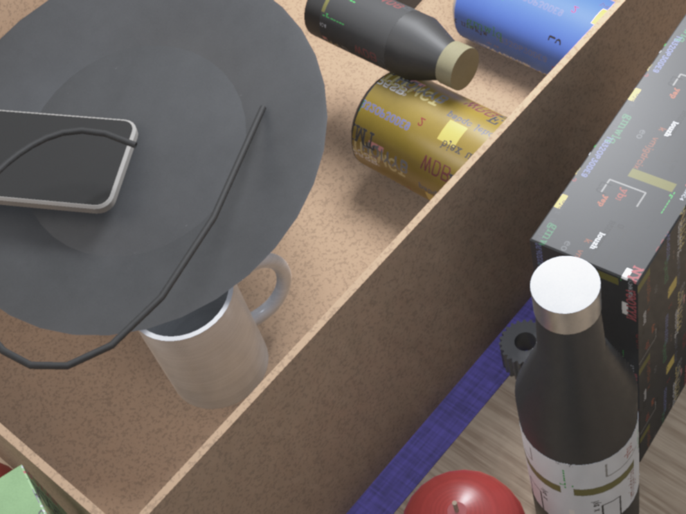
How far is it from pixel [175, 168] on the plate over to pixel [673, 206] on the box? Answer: Somewhere around 337 mm.
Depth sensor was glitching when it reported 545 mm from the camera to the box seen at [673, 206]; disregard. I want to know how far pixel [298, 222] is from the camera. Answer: 873 mm from the camera.
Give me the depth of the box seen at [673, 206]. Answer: Somewhere near 588 mm.
